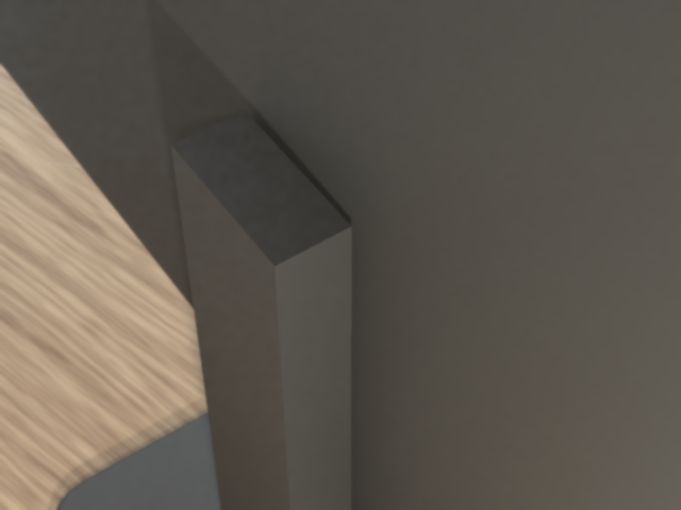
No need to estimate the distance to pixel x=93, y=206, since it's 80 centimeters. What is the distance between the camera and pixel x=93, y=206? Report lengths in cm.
The depth is 80 cm.
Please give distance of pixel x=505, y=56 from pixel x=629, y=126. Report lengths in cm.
I get 3.7 cm.
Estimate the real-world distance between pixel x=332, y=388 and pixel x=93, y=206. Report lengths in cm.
37.5 cm
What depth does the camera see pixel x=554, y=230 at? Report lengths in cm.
Depth: 31.1 cm.
